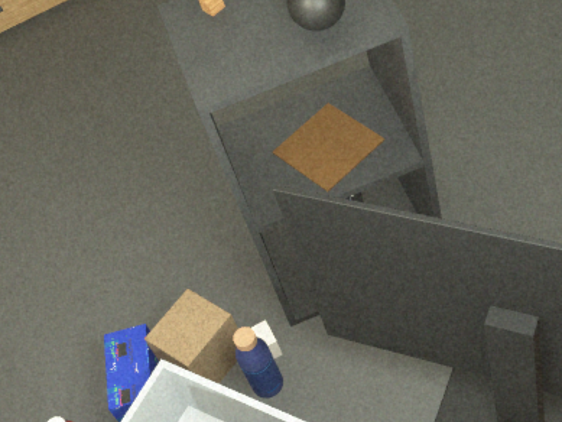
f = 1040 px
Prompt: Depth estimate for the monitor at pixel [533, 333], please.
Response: about 114.1 cm

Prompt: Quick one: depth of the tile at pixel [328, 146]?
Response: about 140.1 cm

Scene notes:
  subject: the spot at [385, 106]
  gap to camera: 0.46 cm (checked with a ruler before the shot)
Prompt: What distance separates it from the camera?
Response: I think there's been a mix-up: it looks like 142.4 cm, not 0.46 cm.

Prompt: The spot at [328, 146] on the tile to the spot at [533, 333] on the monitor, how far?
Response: about 40.1 cm

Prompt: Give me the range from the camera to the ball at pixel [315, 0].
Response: about 114.4 cm

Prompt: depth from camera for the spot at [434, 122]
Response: about 171.4 cm

